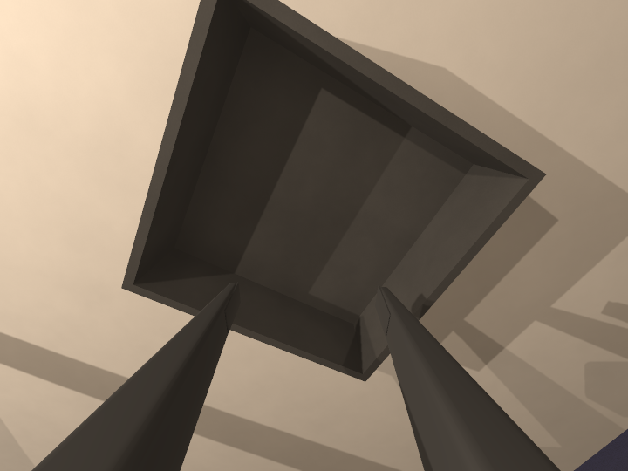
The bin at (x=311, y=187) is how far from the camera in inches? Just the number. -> 9.1
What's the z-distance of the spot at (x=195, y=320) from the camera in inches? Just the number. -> 4.3
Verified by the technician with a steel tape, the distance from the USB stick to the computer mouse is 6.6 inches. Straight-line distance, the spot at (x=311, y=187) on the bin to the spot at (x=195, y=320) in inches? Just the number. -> 6
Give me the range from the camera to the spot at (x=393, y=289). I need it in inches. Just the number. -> 9.9
